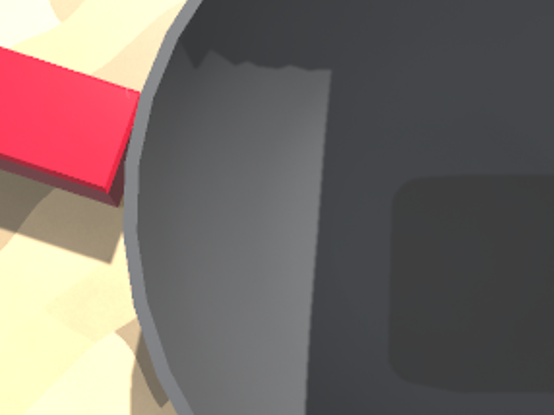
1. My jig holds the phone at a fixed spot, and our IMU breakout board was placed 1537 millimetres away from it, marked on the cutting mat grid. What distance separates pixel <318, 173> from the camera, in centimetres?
around 20.2 cm
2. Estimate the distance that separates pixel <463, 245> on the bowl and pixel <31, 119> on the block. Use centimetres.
around 12.5 cm
